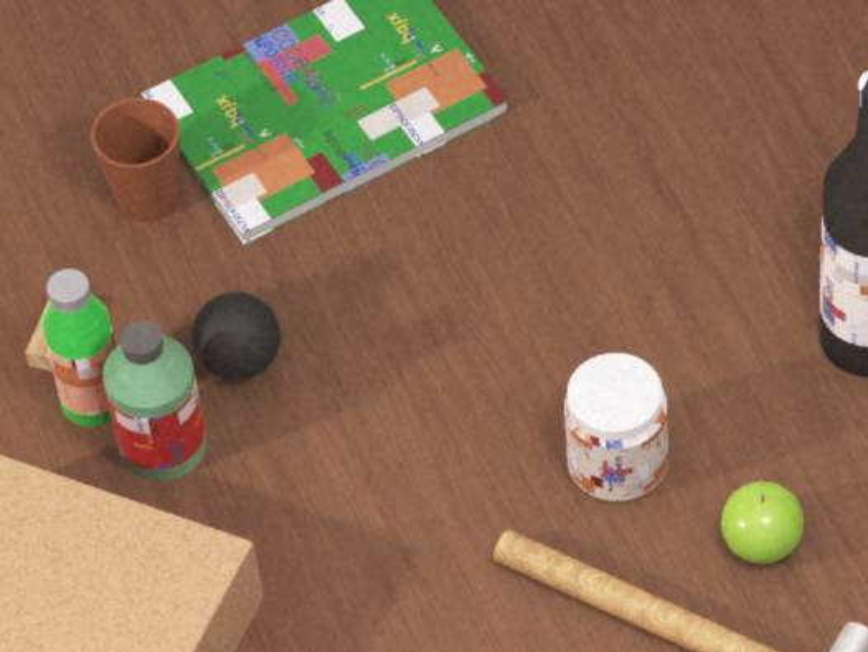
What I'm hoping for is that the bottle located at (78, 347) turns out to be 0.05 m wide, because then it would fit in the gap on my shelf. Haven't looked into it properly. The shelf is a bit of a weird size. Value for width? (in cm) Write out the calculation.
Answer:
Distance from the camera ≈ 304.7 cm
Opposite edges: (50, 354), (113, 340)
Apparent span = √((113 − 50)² + (354 − 340)²) = 65 px
Focal length ≈ 4180 px
True span = distance from the camera × apparent span / focal length = 304.7 × 65 / 4180 = 4.7 cm
